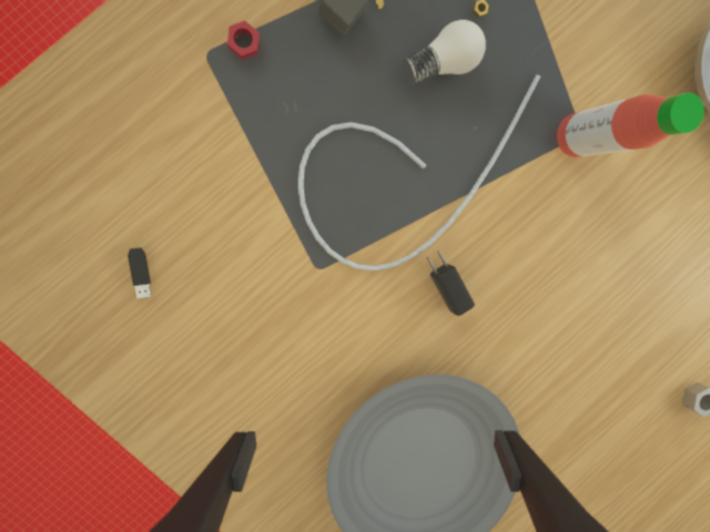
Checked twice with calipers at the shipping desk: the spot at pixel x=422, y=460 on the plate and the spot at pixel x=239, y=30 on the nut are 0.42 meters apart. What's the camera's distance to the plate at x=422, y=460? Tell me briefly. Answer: 0.456 meters.
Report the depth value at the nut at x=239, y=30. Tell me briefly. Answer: 0.366 meters from the camera.
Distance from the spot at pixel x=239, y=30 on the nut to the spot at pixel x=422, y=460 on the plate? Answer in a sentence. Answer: It comes to 0.42 meters.
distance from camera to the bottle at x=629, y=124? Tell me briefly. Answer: 0.349 meters.
